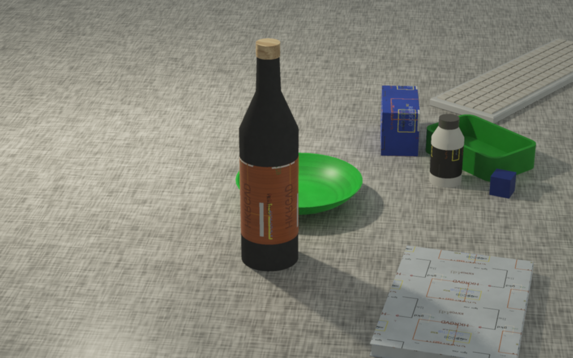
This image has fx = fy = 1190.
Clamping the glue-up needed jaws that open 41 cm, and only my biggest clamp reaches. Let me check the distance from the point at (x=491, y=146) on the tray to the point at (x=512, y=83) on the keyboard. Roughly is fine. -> 25 cm
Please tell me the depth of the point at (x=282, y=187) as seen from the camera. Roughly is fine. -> 151 cm
